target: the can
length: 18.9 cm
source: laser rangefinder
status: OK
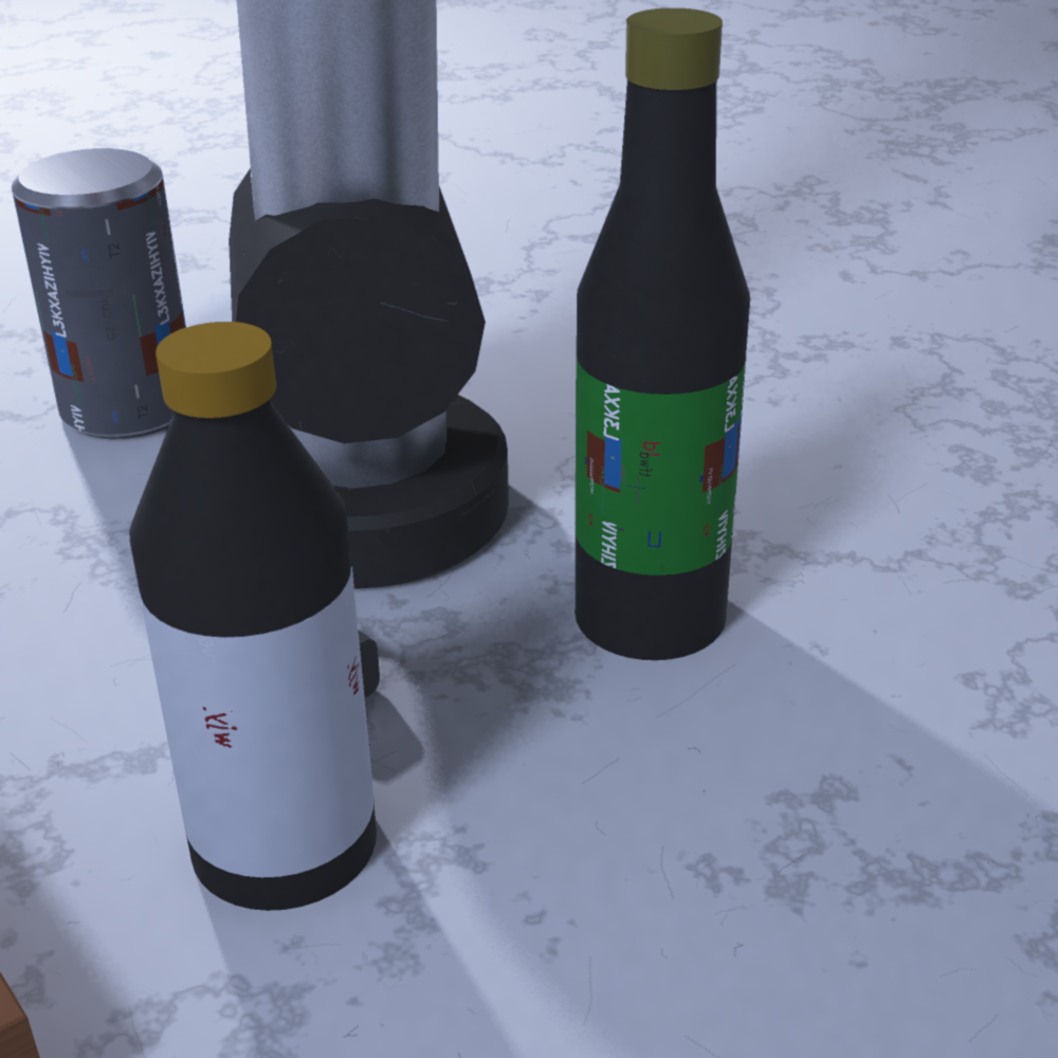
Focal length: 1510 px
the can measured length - 18.9 cm
